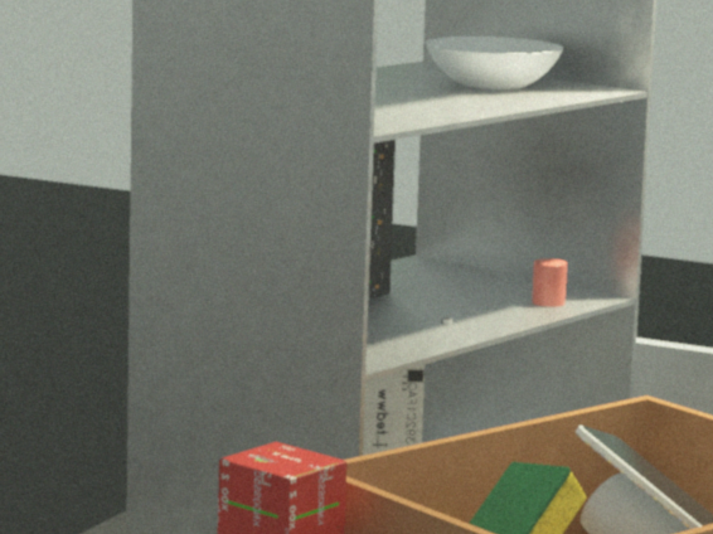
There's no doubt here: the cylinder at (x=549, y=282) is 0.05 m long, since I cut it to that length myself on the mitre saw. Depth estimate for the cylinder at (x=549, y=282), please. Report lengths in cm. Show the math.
Physical size ≈ 5.0 cm (from the question)
Opposite edges: (548, 306), (550, 260)
Size in pixels = √((550 - 548)² + (306 - 260)²) = 46 px
Focal length ≈ 2400 px
Distance = focal length · physical size / size in pixels = 2400 · 5.0 / 46 = 260.9 cm
